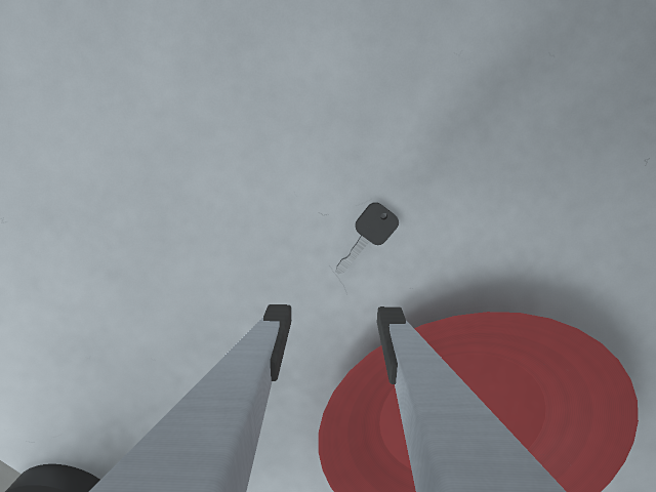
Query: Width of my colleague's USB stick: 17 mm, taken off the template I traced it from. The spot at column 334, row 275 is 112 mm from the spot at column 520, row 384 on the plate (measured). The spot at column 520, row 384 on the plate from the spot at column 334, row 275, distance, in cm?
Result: 11.2
